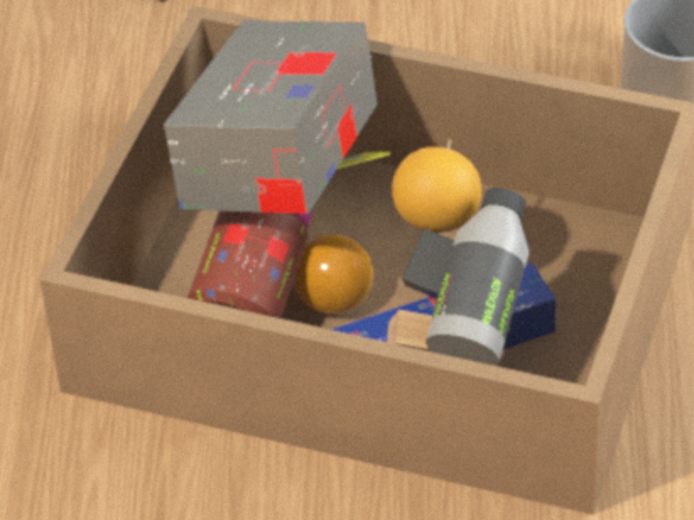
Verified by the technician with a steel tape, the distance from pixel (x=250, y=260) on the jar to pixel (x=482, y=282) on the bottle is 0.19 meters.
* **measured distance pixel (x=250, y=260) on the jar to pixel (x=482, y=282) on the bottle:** 0.19 meters.
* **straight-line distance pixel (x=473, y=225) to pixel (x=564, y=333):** 0.16 meters.
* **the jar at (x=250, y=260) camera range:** 2 meters.
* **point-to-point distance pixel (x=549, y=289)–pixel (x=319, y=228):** 0.22 meters.
